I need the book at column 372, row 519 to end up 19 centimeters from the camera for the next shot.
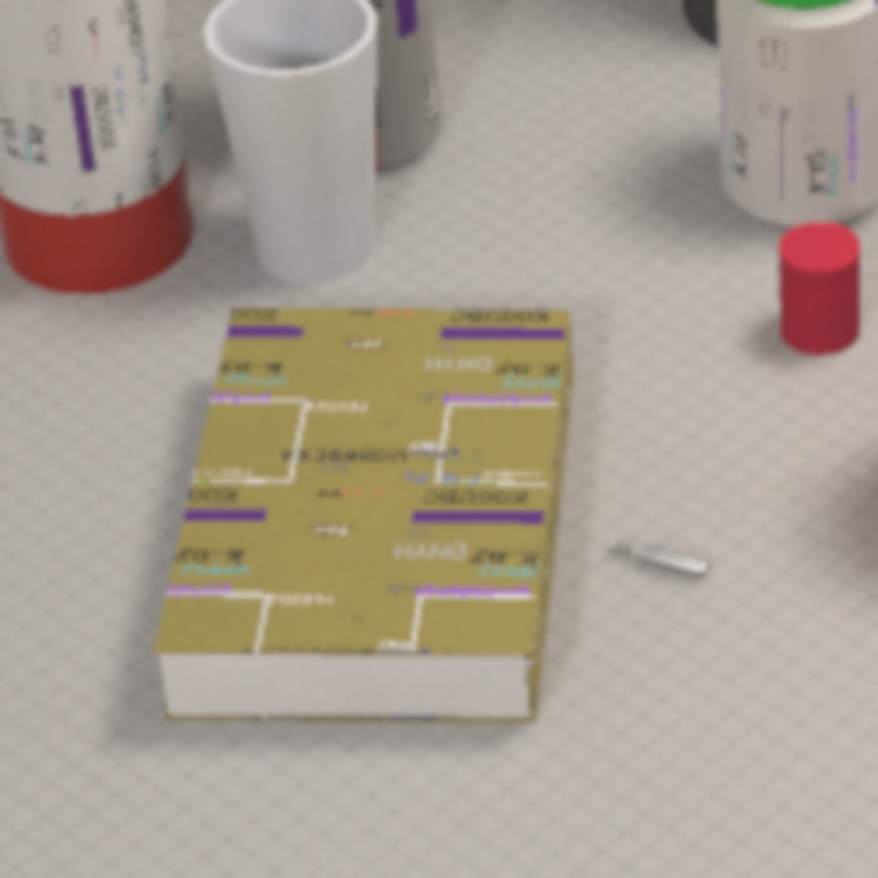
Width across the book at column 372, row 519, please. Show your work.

Depth ≈ 130.4 cm
Edge pixels: (188, 512), (559, 516)
Span in pixels = √((559 - 188)² + (516 - 512)²) = 371 px
Focal length ≈ 3670 px
Physical span = depth × span in pixels / focal length = 130.4 × 371 / 3670 = 13.2 cm
